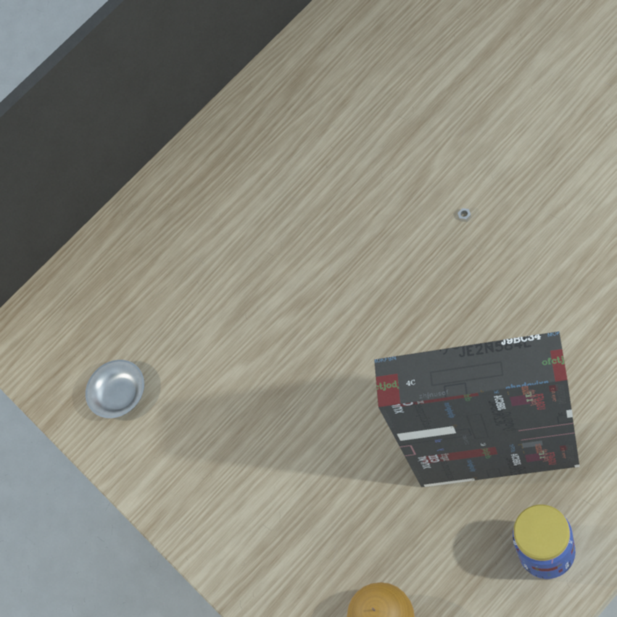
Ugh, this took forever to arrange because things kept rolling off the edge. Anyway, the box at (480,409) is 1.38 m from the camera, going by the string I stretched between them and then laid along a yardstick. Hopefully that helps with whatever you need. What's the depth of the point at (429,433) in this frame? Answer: 1.44 m
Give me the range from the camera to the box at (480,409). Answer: 1.38 m
